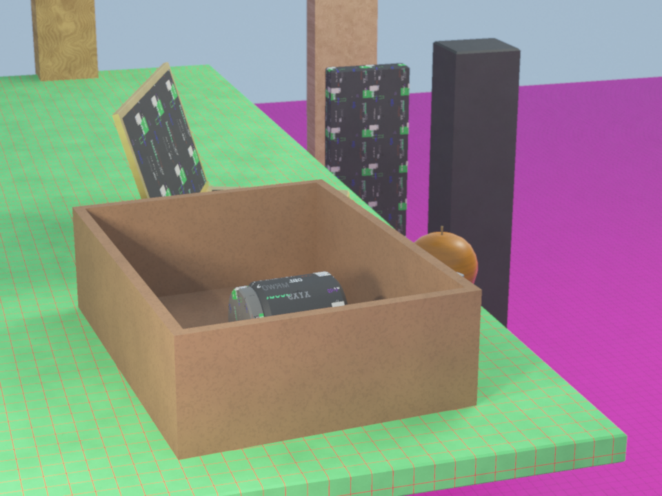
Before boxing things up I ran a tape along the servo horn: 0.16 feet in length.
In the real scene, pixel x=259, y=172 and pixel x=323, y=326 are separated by 2.9 feet, point to point.
